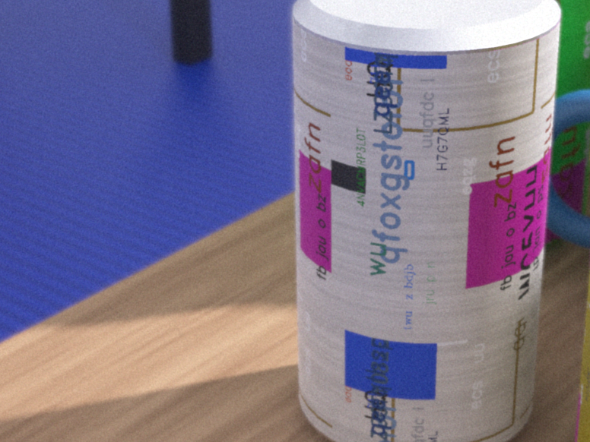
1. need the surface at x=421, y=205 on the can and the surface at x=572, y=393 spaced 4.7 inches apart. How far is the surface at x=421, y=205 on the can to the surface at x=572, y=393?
4 inches
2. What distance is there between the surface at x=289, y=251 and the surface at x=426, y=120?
6.6 inches
